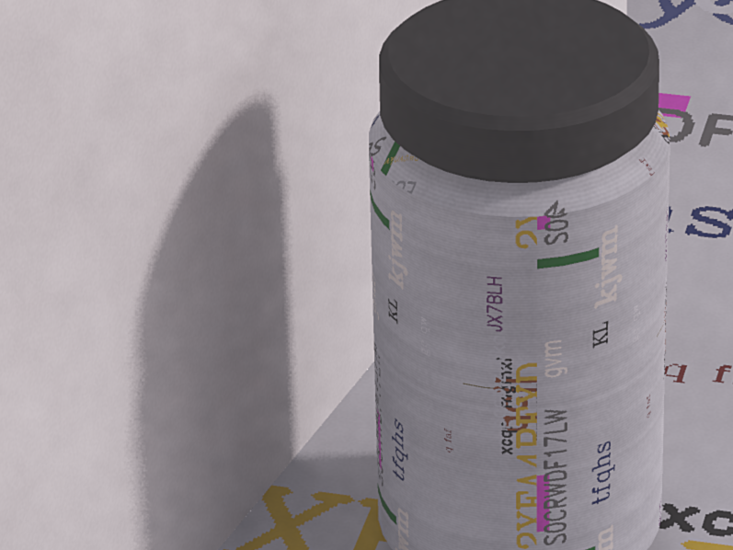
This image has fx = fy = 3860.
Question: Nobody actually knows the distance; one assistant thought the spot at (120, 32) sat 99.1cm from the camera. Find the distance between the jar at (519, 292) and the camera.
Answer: The depth of the jar at (519, 292) is 75.8cm.

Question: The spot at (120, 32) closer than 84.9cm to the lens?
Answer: yes

